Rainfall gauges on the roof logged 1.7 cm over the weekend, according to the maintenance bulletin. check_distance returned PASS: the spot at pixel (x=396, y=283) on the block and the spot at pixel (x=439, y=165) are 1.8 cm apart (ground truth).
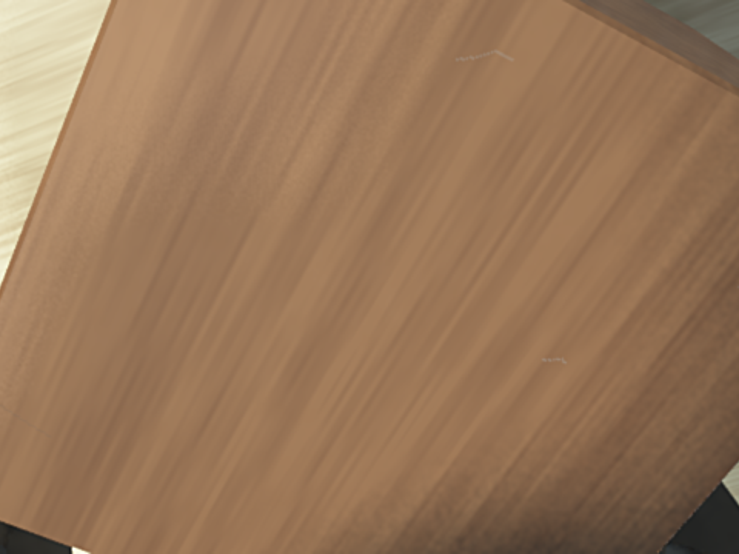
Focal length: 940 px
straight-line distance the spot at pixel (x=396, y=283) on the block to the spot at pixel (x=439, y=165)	1.8 cm
